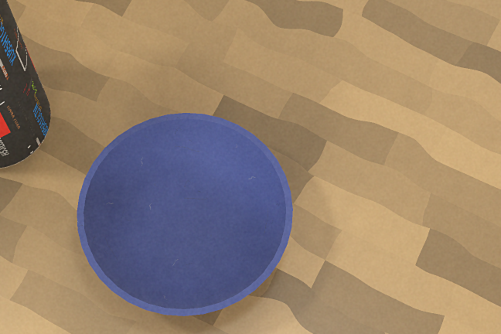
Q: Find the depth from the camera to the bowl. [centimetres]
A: 48.5
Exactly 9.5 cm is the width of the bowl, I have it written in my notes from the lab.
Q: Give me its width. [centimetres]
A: 9.5
